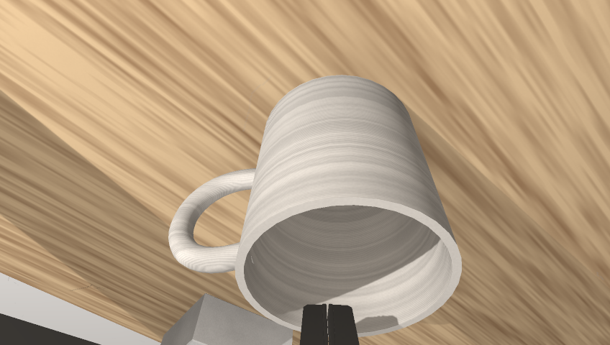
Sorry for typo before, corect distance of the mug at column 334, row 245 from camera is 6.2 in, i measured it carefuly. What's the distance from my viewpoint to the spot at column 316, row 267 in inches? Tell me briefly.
That's 5.8 in.
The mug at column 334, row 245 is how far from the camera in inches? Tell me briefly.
6.2 in, going by the figure you gave.
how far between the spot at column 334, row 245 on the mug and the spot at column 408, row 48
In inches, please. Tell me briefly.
Straight line: 3.2 in.
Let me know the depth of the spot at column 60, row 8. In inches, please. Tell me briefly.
The depth is 5.2 in.
